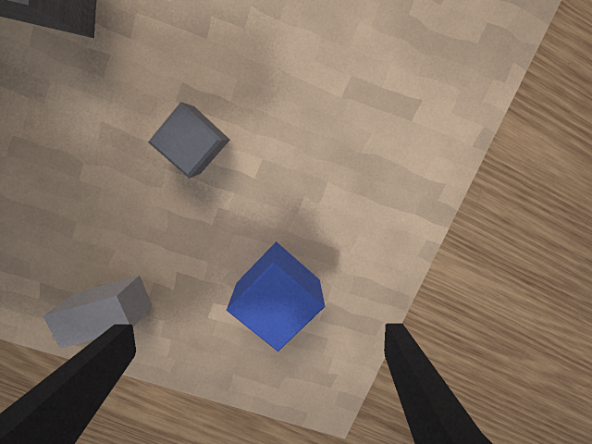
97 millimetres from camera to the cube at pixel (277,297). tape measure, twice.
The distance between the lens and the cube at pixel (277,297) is 97 millimetres.
